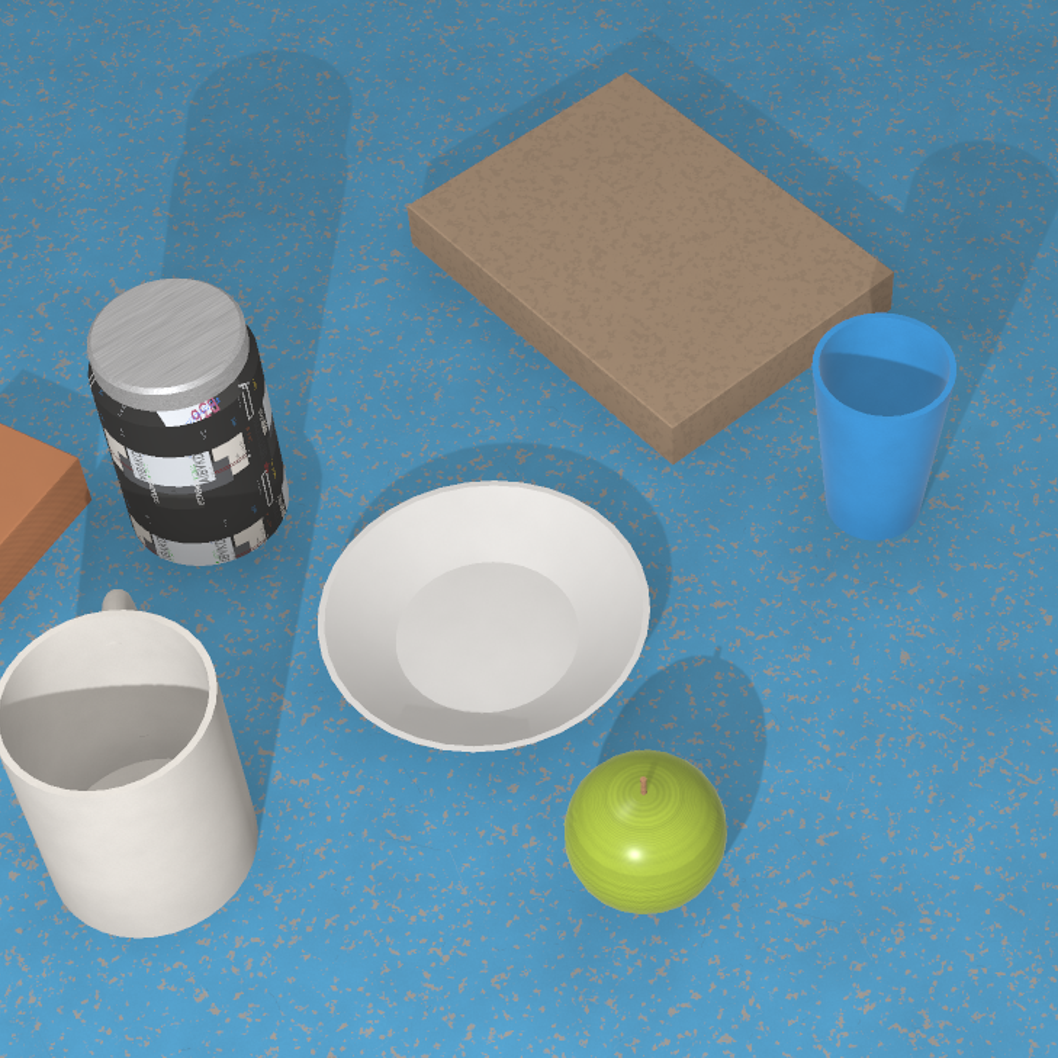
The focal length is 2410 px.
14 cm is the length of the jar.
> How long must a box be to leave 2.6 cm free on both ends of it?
19.2 cm
